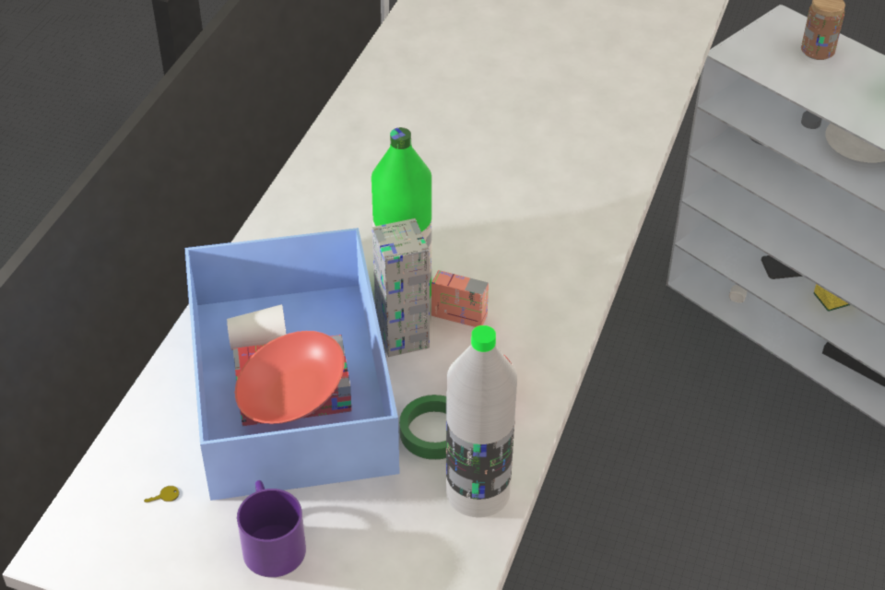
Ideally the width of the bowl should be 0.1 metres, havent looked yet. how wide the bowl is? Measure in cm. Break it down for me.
Distance ≈ 192.7 cm
Endpoints: (237, 404), (342, 351)
Span in the image = √((342 - 237)² + (404 - 351)²) = 118 px
Focal length ≈ 1400 px
Physical span = distance × span in the image / focal length = 192.7 × 118 / 1400 = 16.2 cm
